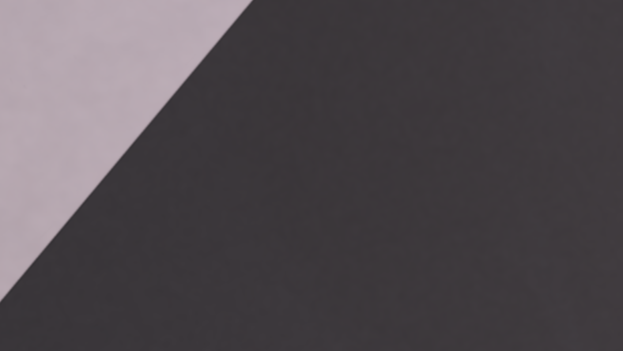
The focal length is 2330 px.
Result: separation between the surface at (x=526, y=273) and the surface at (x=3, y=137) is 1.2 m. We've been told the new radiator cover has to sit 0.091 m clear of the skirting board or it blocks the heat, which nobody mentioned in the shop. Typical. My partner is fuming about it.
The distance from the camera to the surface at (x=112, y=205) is 1.23 m.
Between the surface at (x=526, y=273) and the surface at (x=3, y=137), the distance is 1.2 m.
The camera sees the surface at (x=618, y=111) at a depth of 1.28 m.
